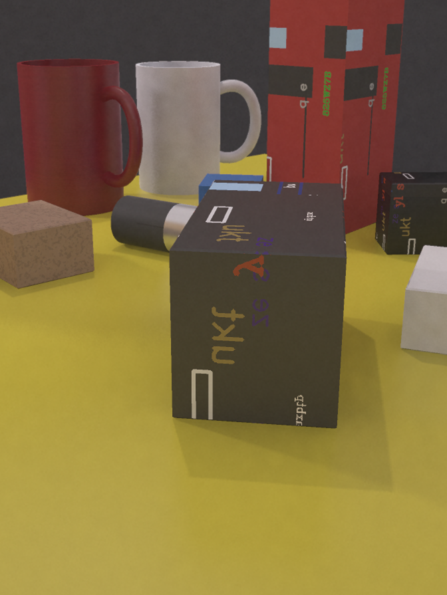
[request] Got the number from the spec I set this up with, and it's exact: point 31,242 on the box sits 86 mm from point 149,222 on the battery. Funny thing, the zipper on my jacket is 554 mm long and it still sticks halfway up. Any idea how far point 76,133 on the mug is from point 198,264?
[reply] I get 334 mm.
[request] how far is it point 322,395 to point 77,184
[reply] Straight line: 357 mm.
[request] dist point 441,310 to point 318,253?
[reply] Straight line: 108 mm.
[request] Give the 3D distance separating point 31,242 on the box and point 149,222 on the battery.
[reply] According to the information above, 86 mm.
